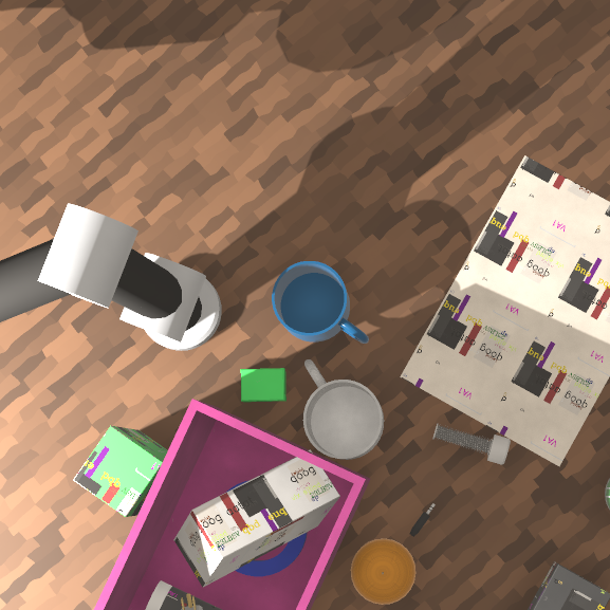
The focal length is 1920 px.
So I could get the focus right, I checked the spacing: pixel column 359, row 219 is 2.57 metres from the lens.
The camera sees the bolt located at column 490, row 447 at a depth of 2.5 metres.
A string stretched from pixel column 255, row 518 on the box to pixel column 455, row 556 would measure 0.31 metres.
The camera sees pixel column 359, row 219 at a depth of 2.57 metres.
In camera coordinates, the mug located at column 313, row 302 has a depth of 2.56 metres.
